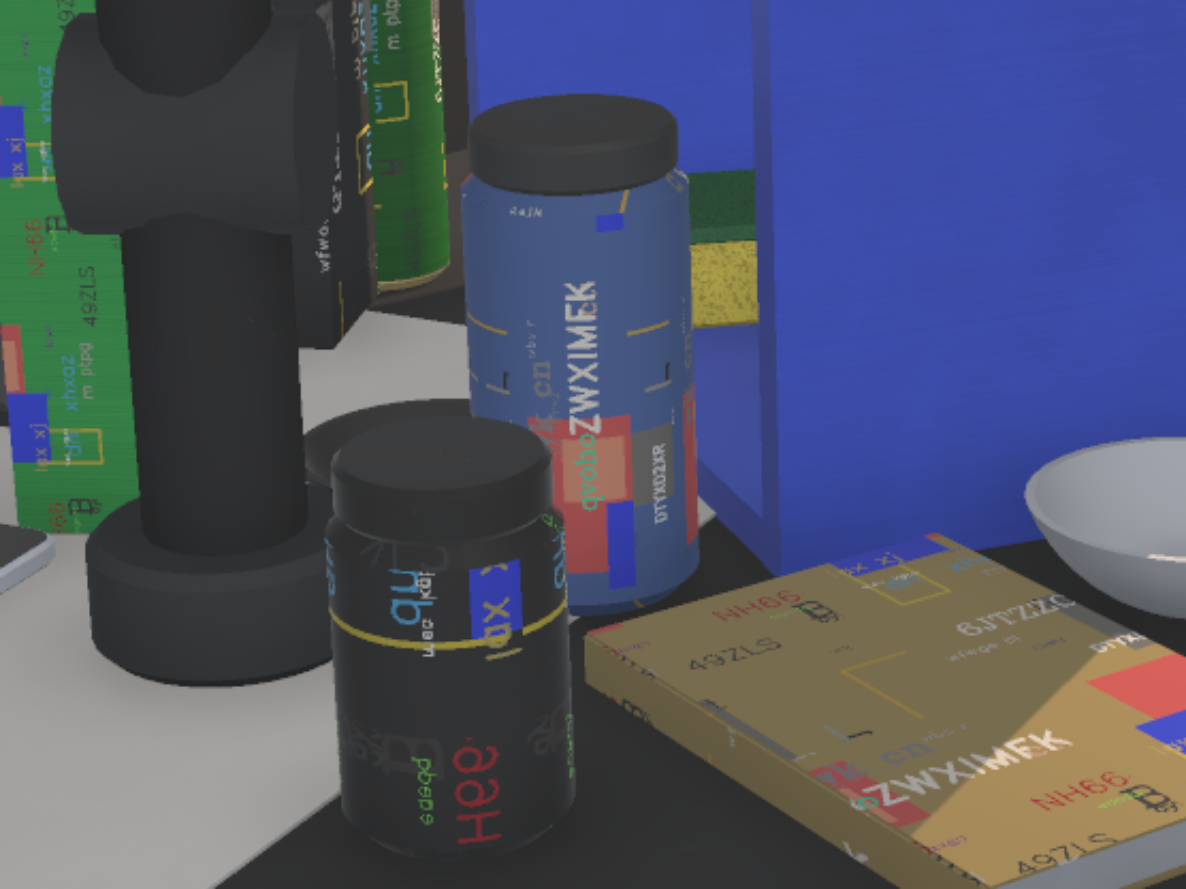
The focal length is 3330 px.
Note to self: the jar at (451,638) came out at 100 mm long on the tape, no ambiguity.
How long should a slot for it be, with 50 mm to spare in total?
150 mm
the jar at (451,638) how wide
53 mm
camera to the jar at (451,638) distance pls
739 mm
